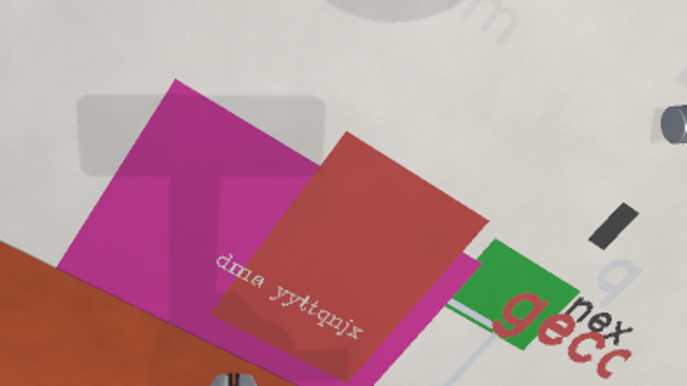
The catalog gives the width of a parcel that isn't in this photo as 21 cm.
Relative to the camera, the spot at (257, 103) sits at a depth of 22.3 cm.
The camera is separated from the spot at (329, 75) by 22.2 cm.
